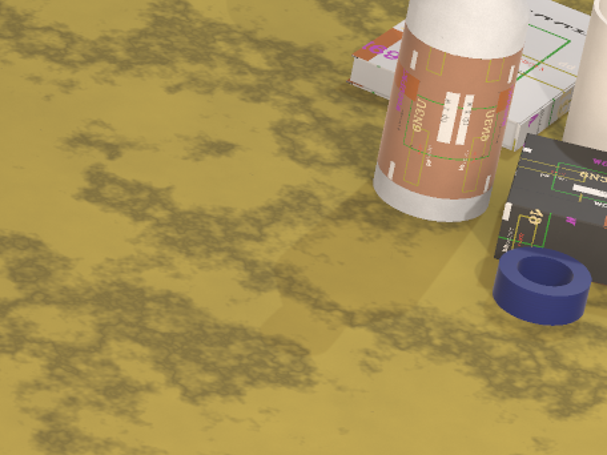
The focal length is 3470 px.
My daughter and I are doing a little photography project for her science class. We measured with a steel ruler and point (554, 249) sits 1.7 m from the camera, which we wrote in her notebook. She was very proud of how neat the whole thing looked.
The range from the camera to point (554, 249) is 1.7 m.
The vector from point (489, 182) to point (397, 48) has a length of 0.15 m.
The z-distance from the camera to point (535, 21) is 1.92 m.
